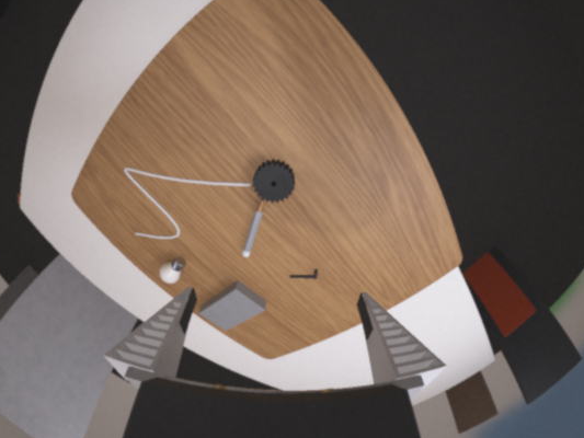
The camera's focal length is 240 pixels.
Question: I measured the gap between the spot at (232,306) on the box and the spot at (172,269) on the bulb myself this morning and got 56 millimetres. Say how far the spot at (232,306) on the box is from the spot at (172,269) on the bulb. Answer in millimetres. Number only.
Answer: 56

